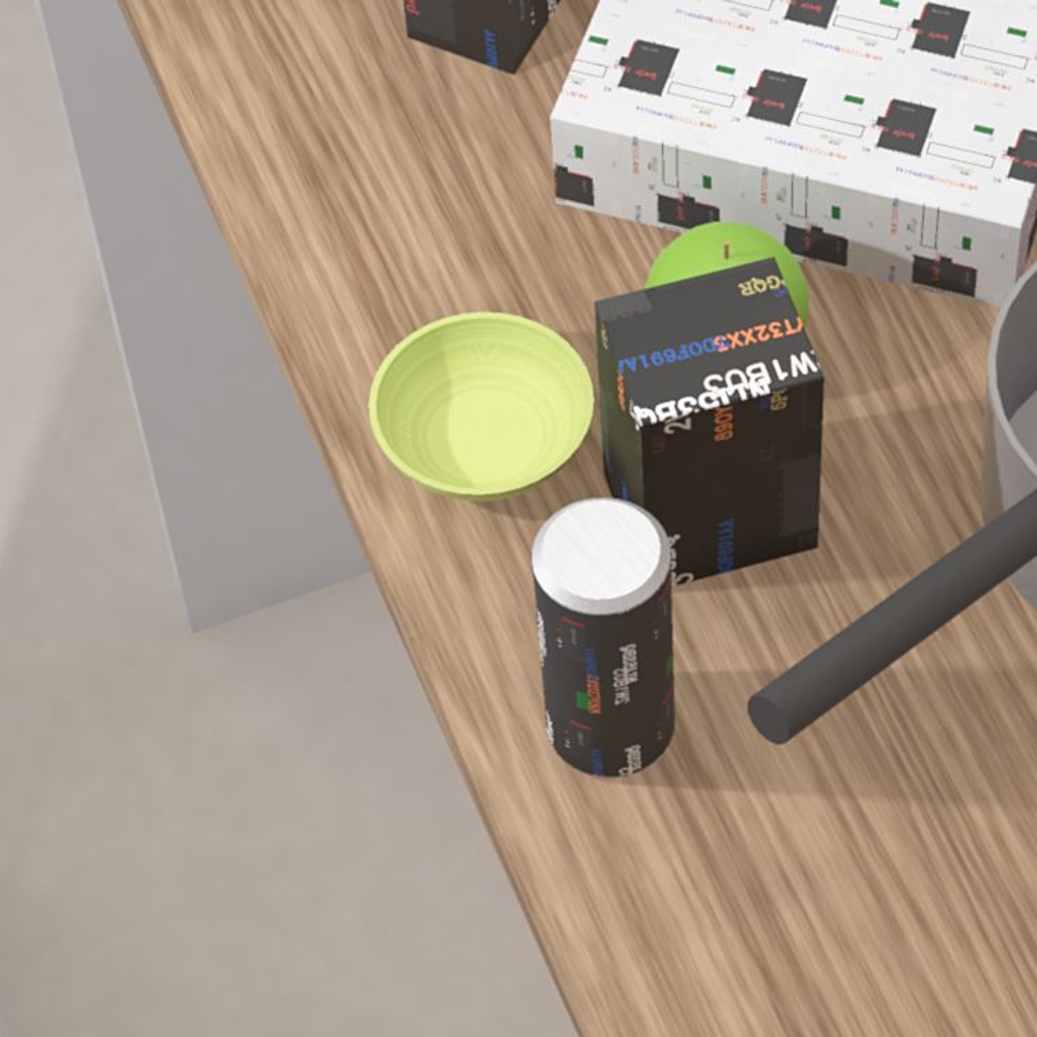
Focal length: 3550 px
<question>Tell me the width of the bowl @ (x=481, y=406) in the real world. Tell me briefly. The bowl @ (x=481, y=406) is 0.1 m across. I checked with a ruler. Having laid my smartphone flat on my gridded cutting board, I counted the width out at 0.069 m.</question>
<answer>0.1 m wide.</answer>
